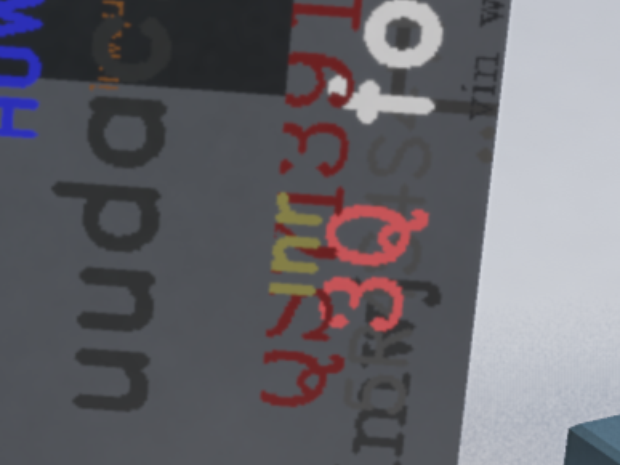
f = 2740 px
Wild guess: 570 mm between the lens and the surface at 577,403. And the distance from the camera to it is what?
Its depth is about 535 mm.

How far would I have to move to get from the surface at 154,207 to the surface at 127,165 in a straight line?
Close to 7 mm.

